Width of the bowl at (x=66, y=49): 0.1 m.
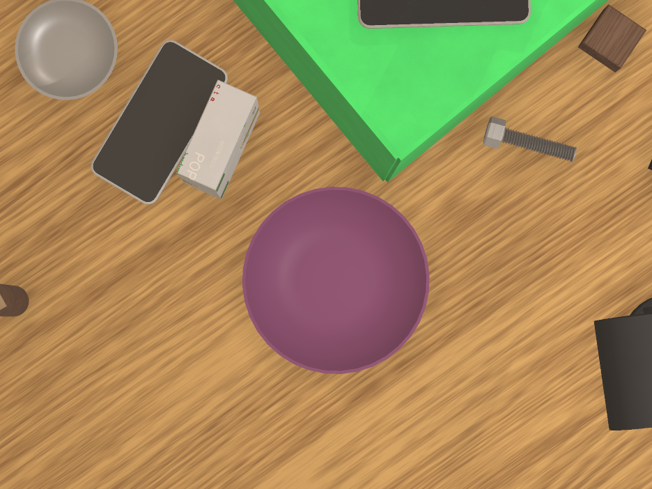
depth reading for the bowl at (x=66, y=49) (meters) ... 2.35
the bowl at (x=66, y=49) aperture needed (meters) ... 0.1
